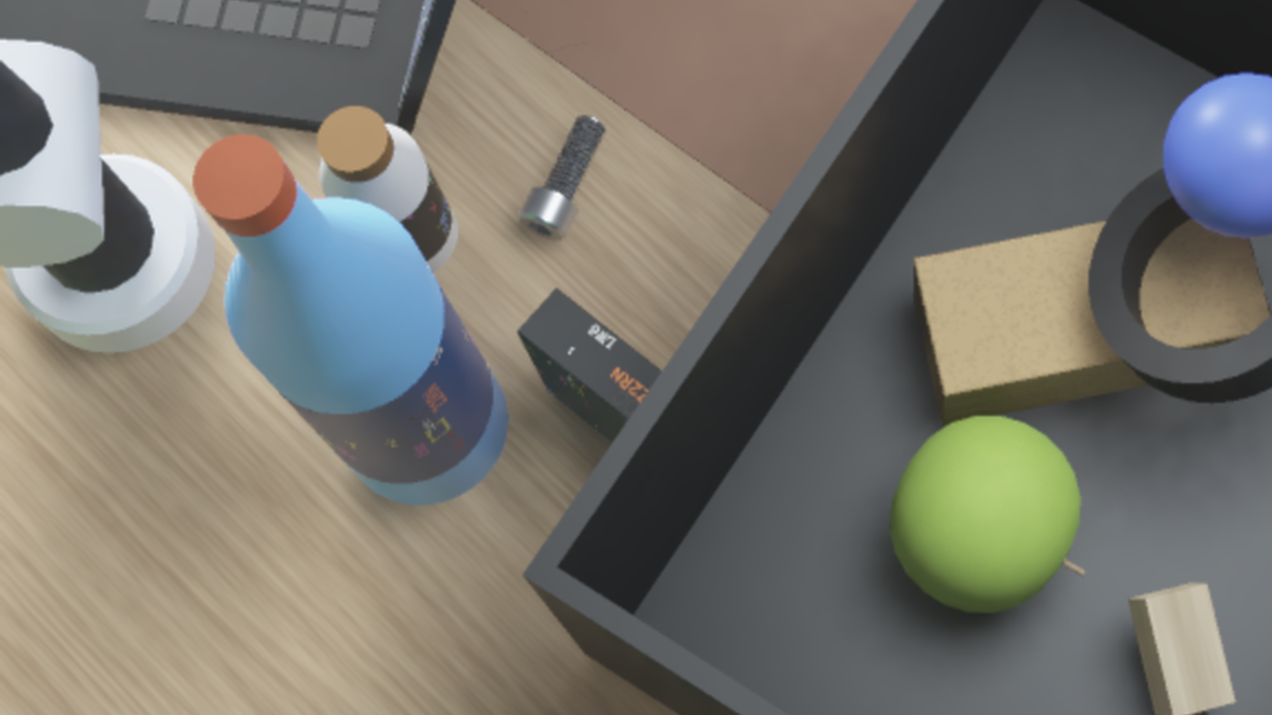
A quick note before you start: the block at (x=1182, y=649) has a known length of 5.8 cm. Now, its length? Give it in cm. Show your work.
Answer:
True span ≈ 5.8 cm, as given
So the length is 5.8 cm.
